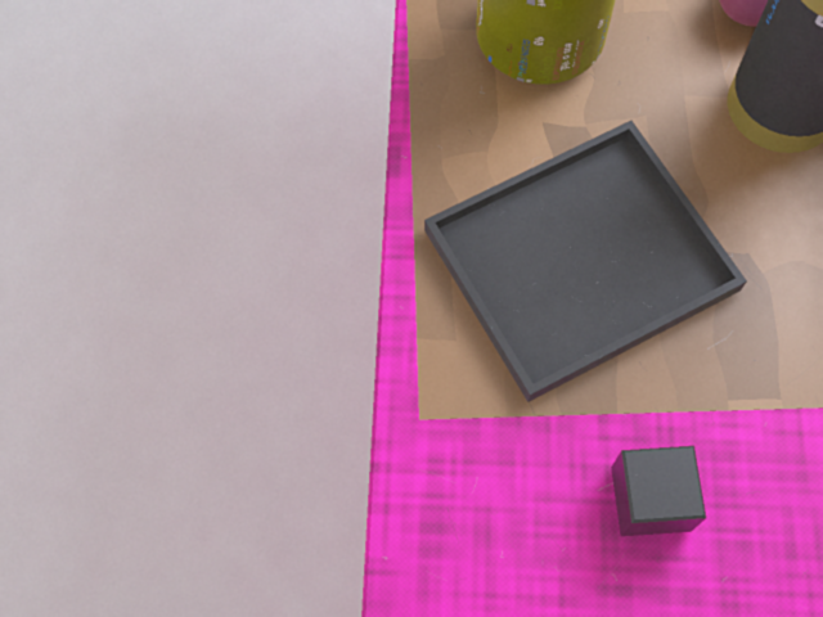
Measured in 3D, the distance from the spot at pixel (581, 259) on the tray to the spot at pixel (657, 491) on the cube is 12.1 cm.
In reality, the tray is 11.6 cm wide.
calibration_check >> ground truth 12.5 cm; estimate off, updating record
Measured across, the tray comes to 12.5 cm.
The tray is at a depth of 55.2 cm.
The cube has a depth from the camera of 47.7 cm.
